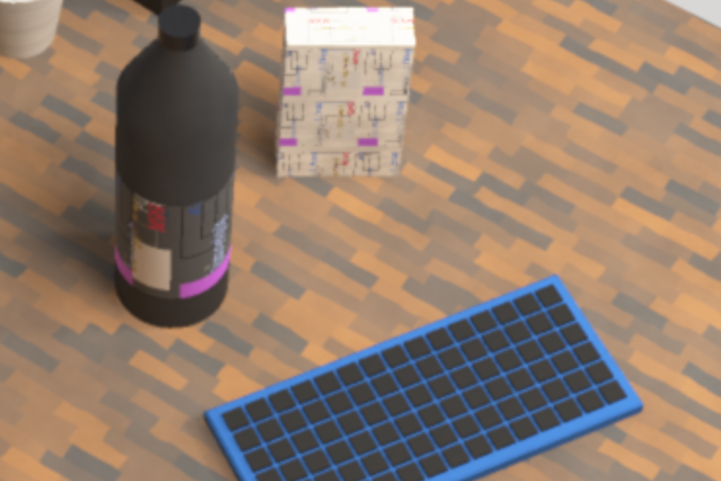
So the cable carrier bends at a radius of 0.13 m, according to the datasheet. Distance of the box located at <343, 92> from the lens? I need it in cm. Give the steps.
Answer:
True span ~ 9.9 cm
Edge pixels: (279, 92), (408, 92)
Apparent span = 408 - 279 = 129 px
Focal length ~ 2930 px
Distance from the camera = focal length * true span / apparent span = 2930 * 9.9 / 129 = 224.9 cm
